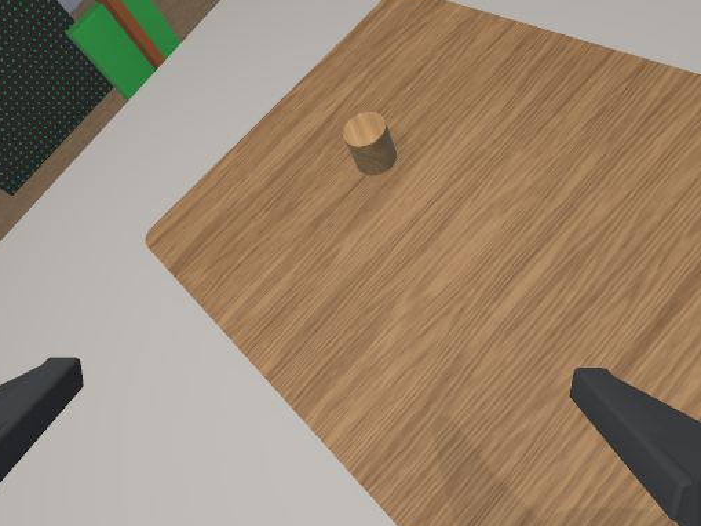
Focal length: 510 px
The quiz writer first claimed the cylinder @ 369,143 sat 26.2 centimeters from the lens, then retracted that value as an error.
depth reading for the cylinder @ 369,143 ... 32.8 centimeters
